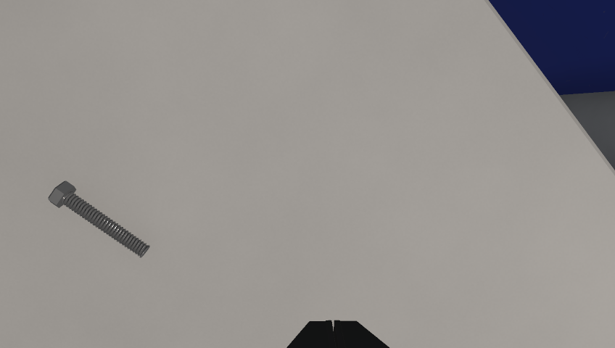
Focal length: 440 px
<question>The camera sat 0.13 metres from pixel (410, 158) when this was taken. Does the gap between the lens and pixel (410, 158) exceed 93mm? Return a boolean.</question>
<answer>true</answer>
